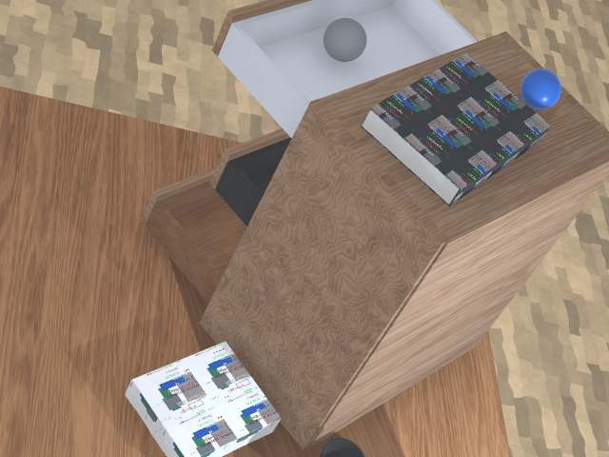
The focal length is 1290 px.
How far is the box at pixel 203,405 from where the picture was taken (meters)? 1.84
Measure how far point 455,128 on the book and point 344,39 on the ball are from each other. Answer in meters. 0.26
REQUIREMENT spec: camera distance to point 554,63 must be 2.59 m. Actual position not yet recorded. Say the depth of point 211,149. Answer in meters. 2.25
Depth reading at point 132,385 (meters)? 1.83
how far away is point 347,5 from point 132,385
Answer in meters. 0.64
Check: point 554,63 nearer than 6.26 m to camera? Yes
